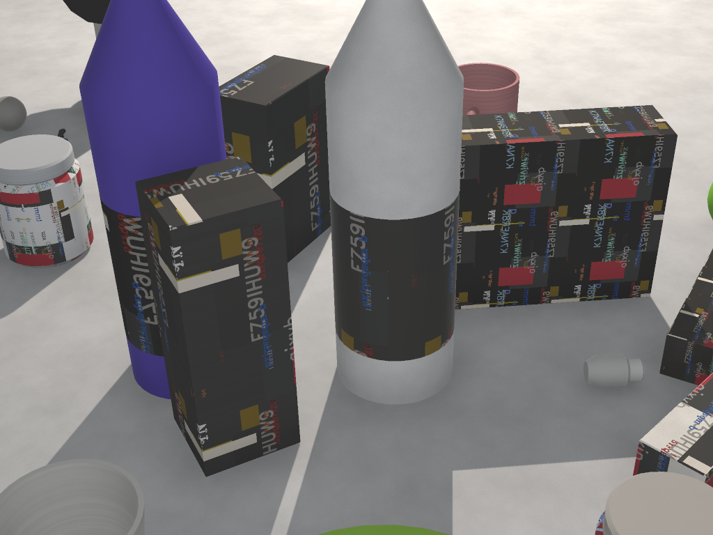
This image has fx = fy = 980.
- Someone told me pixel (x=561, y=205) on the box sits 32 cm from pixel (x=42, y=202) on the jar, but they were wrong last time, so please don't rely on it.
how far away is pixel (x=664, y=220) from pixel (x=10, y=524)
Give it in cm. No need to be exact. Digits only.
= 65
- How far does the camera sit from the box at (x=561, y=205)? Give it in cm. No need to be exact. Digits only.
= 76
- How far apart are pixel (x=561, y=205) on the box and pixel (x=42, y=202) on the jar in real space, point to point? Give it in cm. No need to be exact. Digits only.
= 43
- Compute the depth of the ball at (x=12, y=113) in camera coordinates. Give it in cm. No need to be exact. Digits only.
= 110
